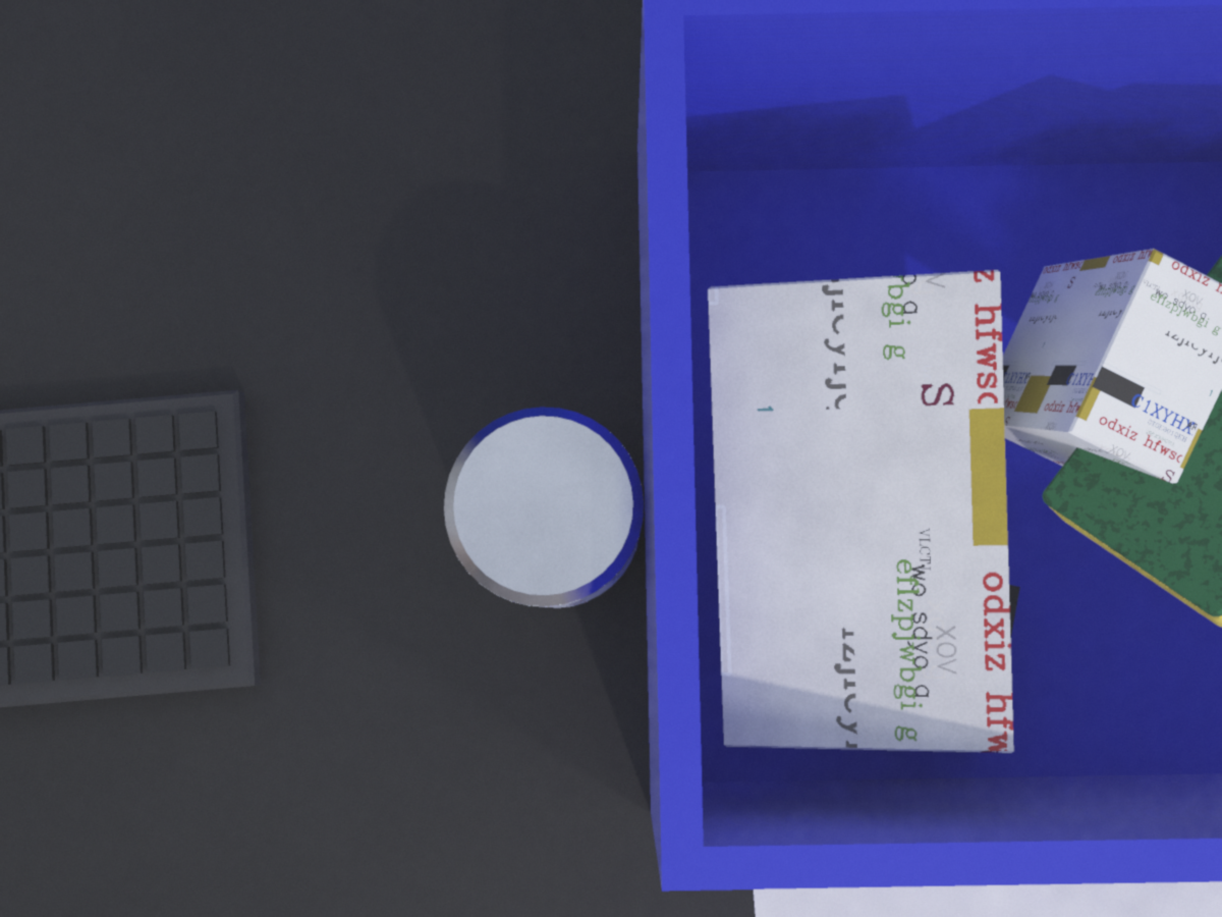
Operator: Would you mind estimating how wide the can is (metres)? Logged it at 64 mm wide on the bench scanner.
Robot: 0.064
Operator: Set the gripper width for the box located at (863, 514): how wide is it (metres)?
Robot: 0.087
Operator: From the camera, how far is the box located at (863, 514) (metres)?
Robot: 0.421
